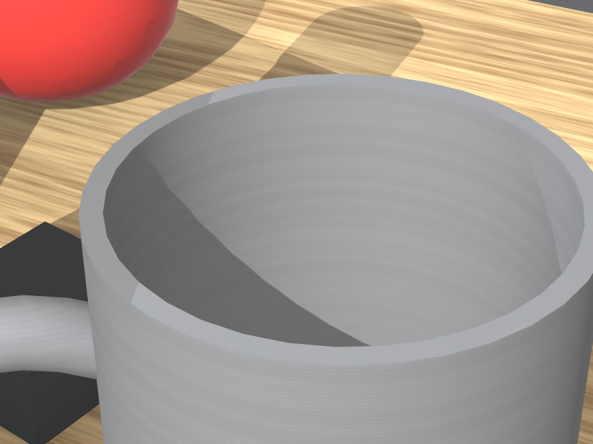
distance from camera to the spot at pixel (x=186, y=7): 458 mm.
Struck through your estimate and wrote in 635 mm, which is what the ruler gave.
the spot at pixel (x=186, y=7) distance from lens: 635 mm.
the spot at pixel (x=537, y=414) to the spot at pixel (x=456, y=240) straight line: 67 mm.
